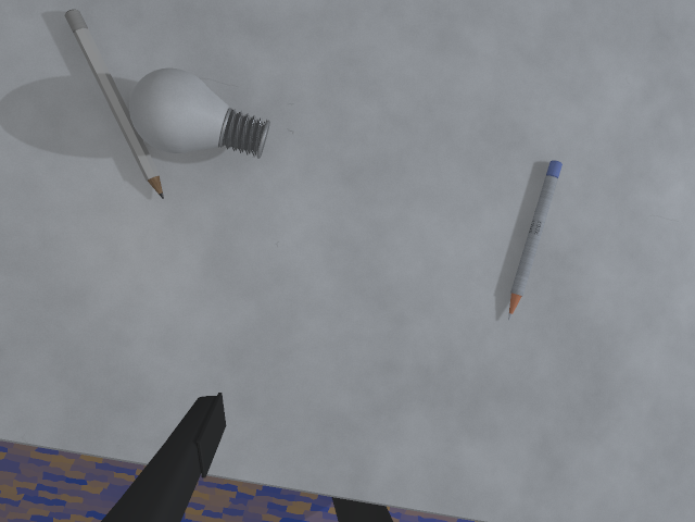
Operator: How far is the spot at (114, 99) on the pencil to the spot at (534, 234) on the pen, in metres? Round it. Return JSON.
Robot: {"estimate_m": 0.3}
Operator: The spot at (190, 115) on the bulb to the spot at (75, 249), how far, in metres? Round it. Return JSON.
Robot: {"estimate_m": 0.12}
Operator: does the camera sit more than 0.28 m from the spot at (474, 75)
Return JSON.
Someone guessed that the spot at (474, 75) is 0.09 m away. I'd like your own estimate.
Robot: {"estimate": true}
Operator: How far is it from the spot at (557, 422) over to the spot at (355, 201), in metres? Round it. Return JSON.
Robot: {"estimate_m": 0.23}
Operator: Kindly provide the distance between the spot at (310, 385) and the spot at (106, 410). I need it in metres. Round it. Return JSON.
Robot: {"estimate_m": 0.13}
